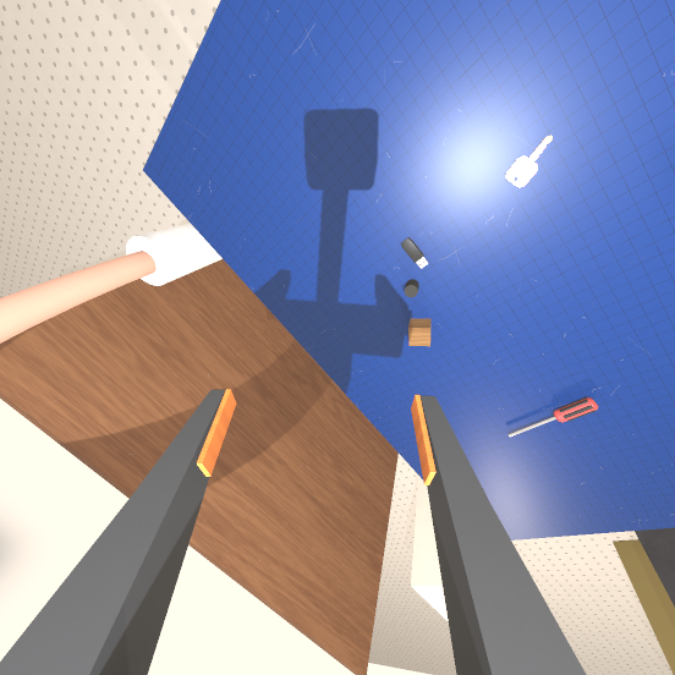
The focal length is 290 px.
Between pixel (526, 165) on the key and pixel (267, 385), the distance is 70 centimetres.
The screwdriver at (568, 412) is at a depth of 42 centimetres.
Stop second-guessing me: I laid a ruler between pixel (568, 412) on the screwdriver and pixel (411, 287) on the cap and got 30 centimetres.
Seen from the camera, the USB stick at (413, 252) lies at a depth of 38 centimetres.
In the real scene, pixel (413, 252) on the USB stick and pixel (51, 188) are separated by 213 centimetres, point to point.
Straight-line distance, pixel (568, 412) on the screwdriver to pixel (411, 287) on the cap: 30 centimetres.
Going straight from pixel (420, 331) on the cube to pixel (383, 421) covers 23 centimetres.
